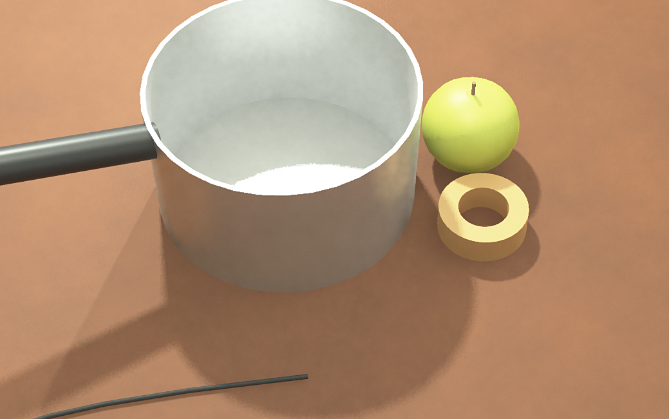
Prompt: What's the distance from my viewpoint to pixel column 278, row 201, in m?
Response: About 0.902 m from the camera.

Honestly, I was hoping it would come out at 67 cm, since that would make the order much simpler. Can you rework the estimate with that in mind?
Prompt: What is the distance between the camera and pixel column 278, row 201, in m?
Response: It's roughly 0.902 m from the lens.

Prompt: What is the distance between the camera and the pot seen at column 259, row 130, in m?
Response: Roughly 1.054 m.

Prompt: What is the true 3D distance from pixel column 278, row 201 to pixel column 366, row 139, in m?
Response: Roughly 0.16 m.

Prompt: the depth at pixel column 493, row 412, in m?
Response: Somewhere near 0.916 m.

